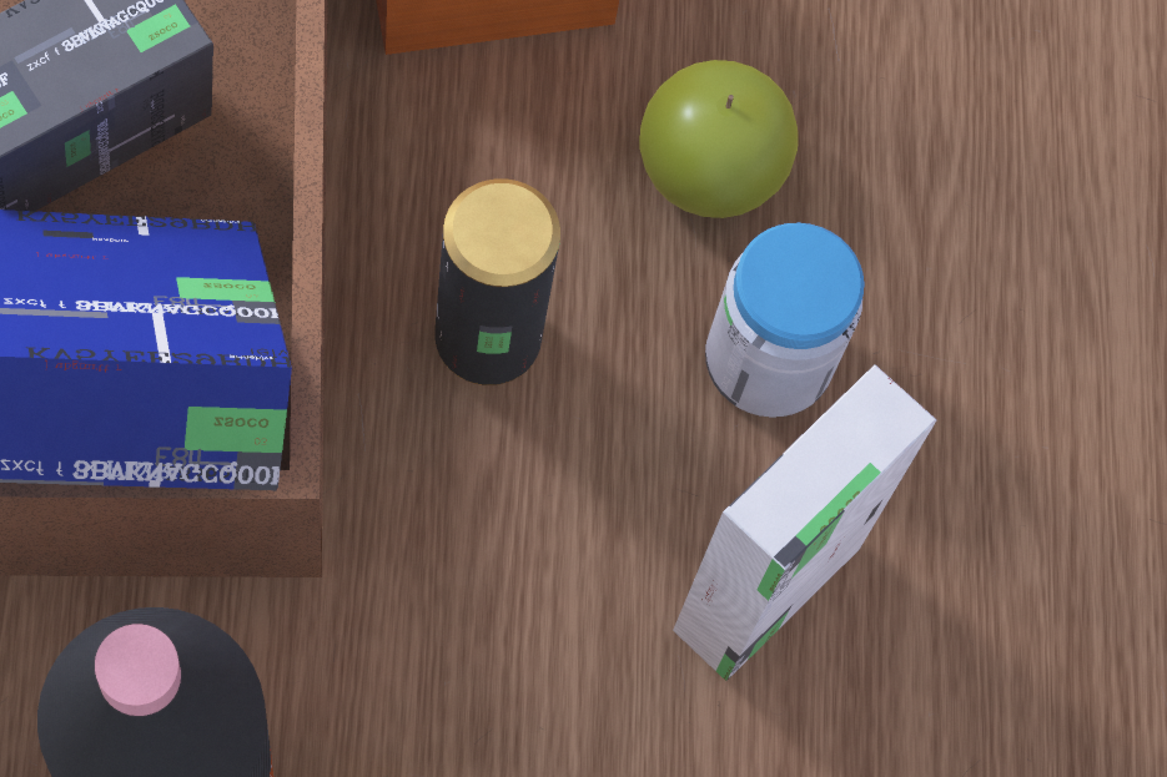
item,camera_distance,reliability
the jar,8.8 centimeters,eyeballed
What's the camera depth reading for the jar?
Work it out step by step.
Real span: about 6.2 cm
Endpoints: (724, 291), (845, 348)
Span in pixels = sqrt((845 - 724)^2 + (348 - 291)^2) = 134 px
Focal length: about 2710 px
Depth = focal length * real span / span in pixels = 2710 * 6.2 / 134 = 125.4 cm
